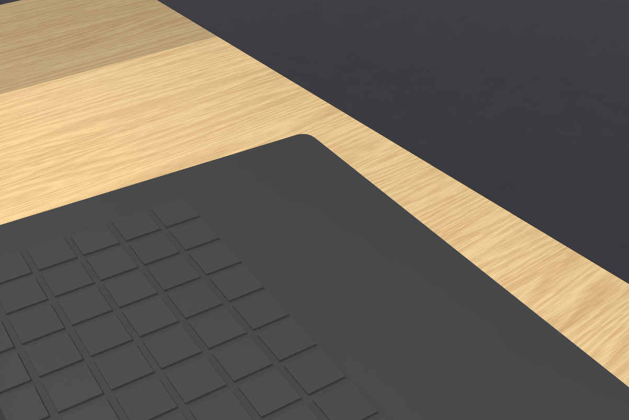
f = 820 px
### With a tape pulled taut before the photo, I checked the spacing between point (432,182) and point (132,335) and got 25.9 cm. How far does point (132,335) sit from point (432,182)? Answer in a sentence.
The stated value is 25.9 cm.

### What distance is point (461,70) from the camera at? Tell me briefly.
Depth: 270.4 cm.

